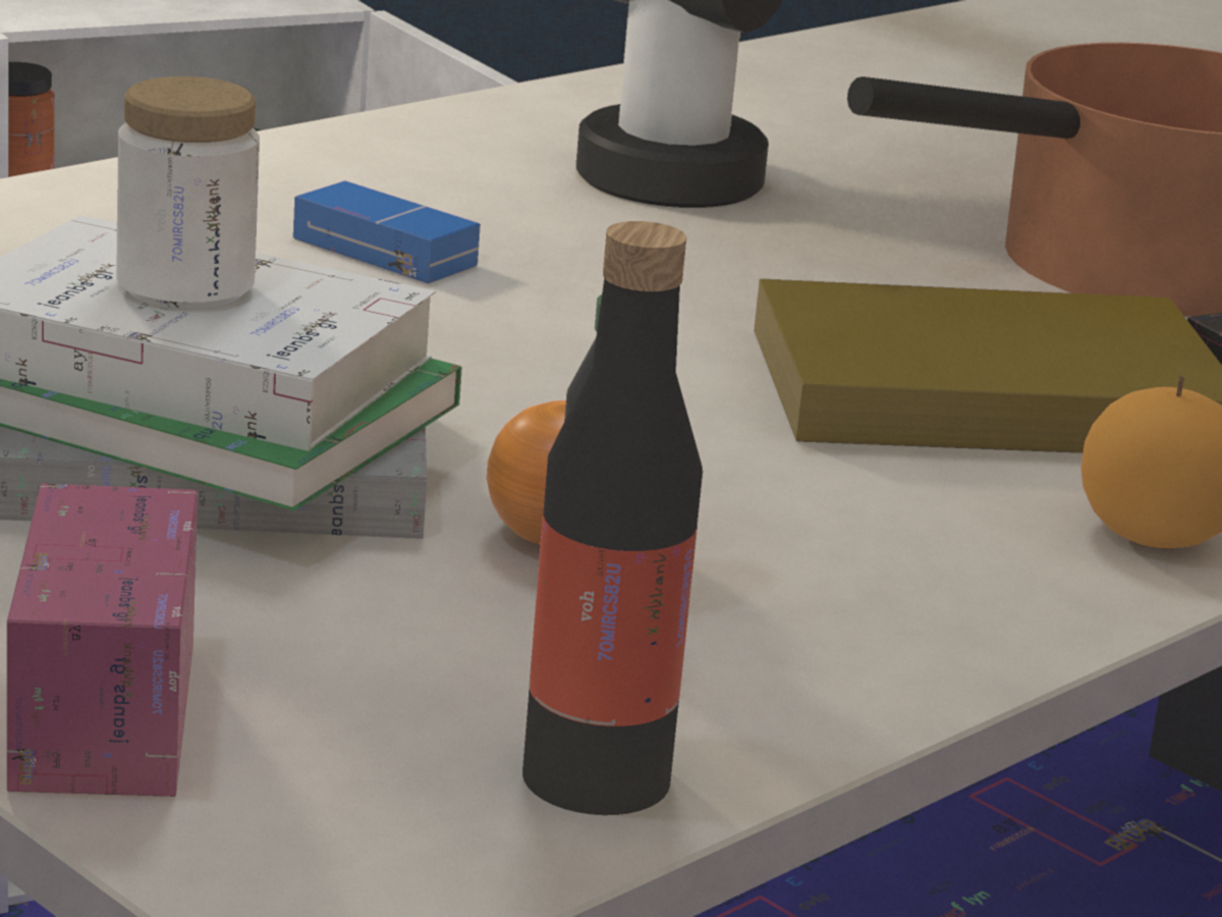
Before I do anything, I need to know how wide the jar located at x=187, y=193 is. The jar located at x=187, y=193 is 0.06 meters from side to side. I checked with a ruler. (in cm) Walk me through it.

Actual size = 6.0 cm, as given
Answer: 6.0 cm
